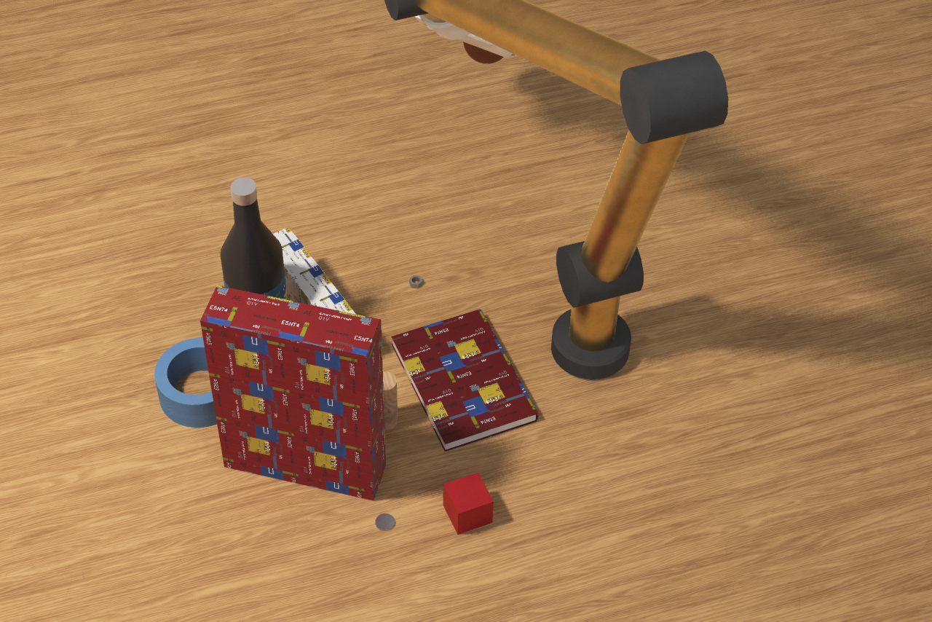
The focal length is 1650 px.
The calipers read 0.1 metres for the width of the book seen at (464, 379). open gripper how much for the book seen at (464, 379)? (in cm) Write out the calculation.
Physical size ≈ 10.0 cm (from the question)
There's nothing to calculate: the width is 10.0 cm.
